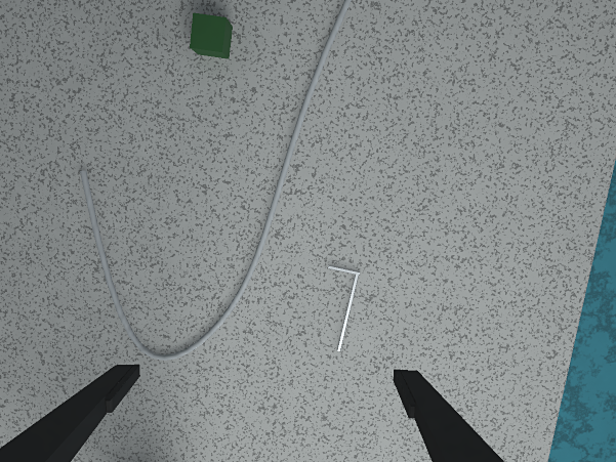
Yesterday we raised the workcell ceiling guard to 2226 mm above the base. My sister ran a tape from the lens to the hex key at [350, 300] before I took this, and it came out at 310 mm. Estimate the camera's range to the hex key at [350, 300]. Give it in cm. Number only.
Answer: 31
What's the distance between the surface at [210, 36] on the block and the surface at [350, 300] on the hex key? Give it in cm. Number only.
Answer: 18.6
